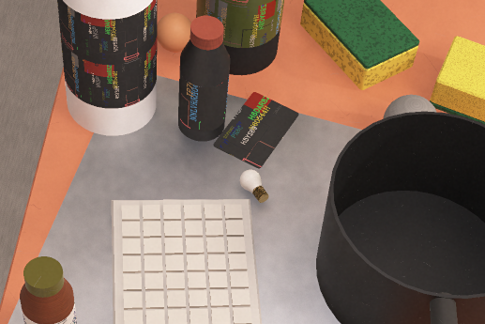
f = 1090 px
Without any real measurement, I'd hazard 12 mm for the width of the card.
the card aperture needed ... 55 mm
